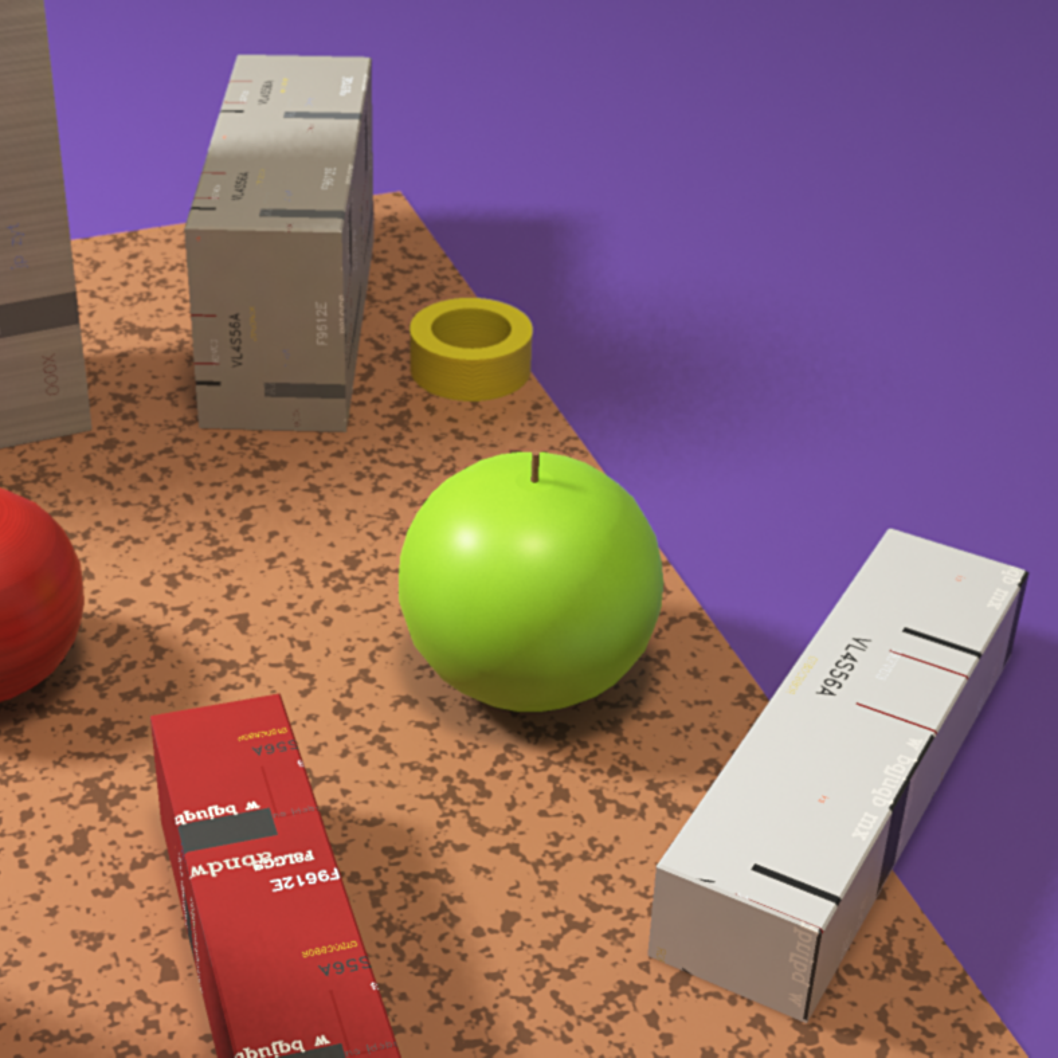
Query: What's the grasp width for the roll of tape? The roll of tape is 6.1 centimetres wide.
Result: 6.1 centimetres wide.
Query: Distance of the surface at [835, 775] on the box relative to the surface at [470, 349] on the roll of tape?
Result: I get 36 centimetres.
